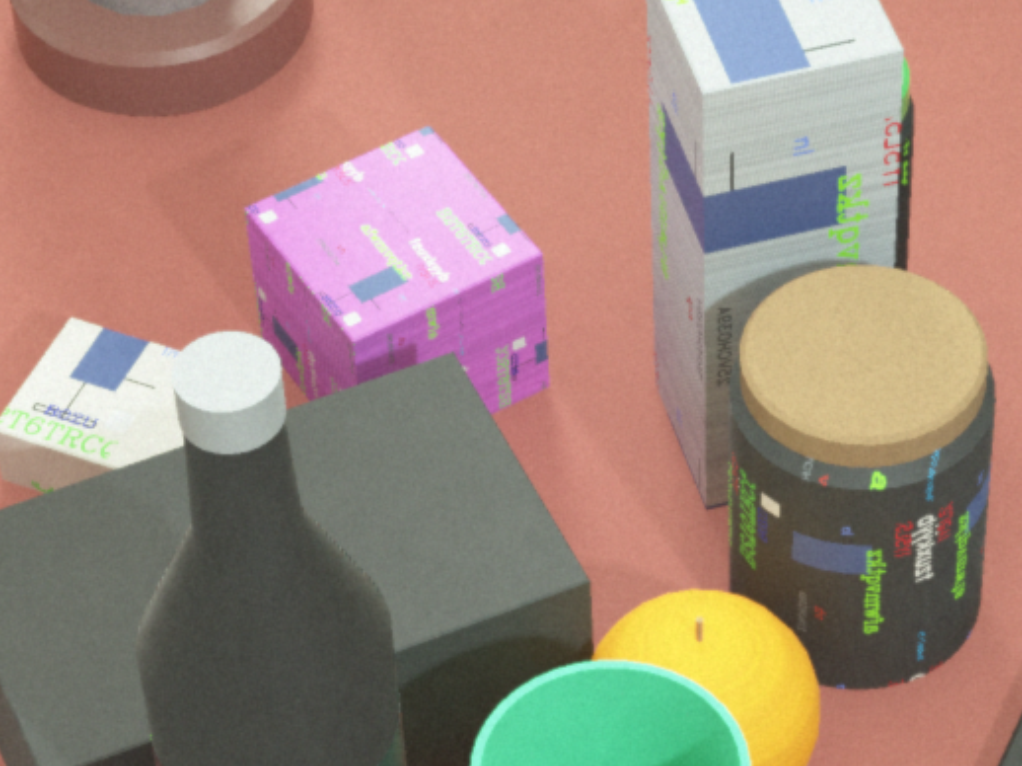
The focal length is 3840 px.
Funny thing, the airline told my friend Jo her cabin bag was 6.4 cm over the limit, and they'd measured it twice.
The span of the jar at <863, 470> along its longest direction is 15 cm.
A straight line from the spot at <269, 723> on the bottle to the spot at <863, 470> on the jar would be 25.1 cm long.
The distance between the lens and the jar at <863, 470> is 125.4 cm.
